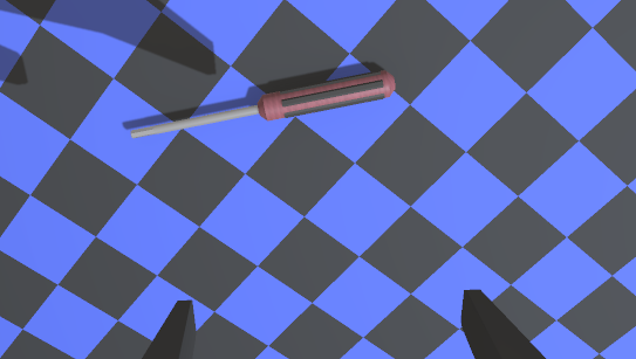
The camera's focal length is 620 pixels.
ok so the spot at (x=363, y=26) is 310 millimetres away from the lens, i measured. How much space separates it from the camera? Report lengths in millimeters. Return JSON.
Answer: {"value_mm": 310}
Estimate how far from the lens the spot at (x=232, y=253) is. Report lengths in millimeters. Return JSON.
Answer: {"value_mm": 358}
